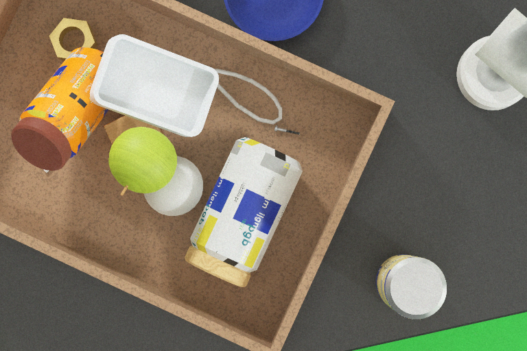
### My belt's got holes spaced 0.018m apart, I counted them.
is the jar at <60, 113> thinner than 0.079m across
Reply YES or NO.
YES.

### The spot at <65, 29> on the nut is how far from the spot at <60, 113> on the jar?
The direct distance between the spot at <60, 113> on the jar and the spot at <65, 29> on the nut works out to 0.122m.

